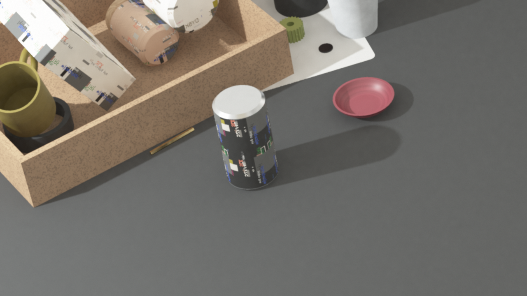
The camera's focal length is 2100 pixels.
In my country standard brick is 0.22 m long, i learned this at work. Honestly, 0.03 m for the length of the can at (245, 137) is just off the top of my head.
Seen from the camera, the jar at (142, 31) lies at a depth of 2.83 m.
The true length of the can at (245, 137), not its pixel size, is 0.13 m.
